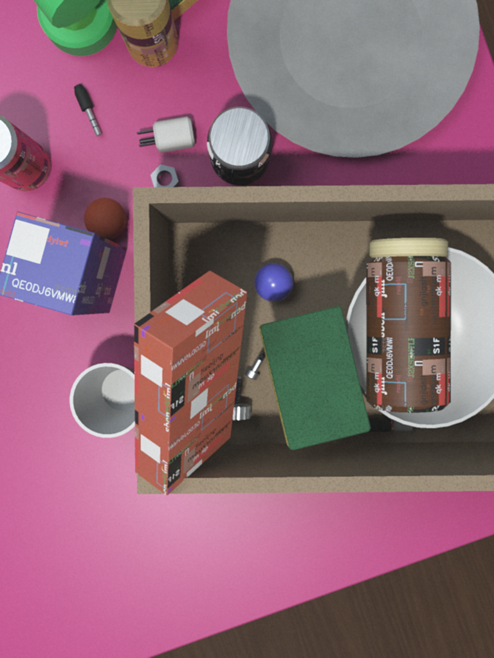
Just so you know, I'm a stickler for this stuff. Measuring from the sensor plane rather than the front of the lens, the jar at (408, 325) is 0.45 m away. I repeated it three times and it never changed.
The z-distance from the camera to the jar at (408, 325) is 0.45 m.
